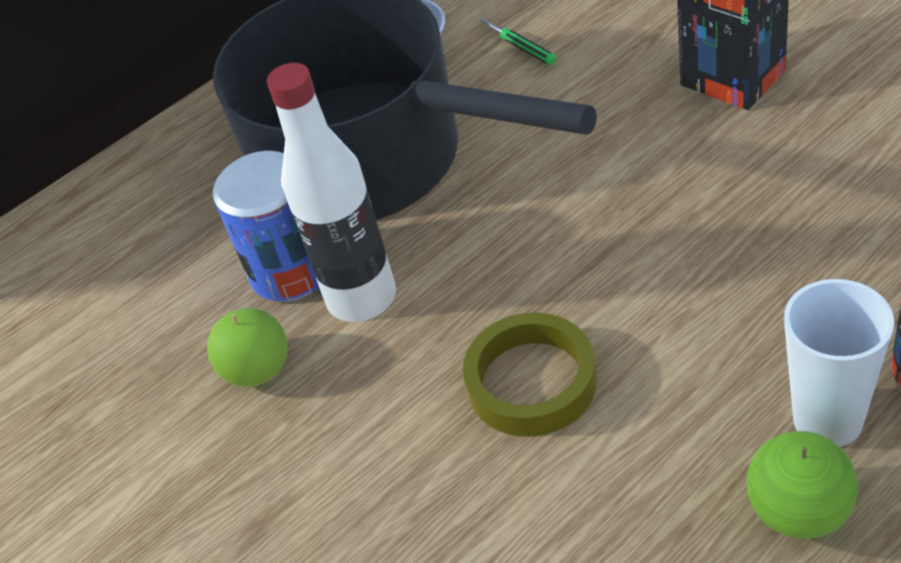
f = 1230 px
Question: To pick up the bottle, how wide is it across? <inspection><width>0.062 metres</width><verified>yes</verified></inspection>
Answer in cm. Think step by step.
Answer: Physical size ~ 6.2 cm (given)
Answer: 6.2 cm
